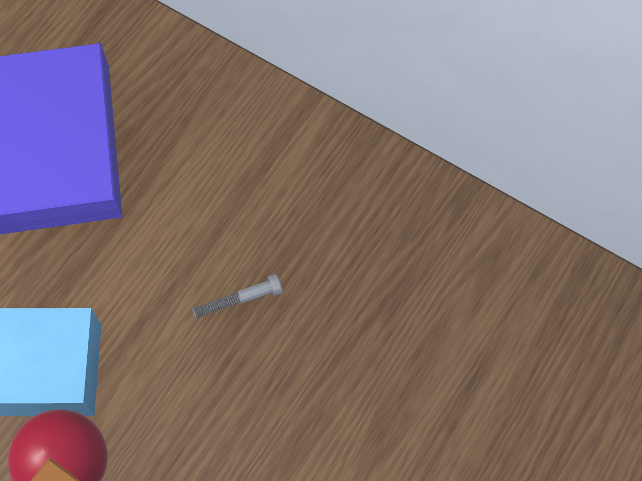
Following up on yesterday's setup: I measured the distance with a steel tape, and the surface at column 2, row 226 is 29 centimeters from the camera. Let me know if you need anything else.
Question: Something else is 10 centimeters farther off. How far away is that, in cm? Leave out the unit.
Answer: 39

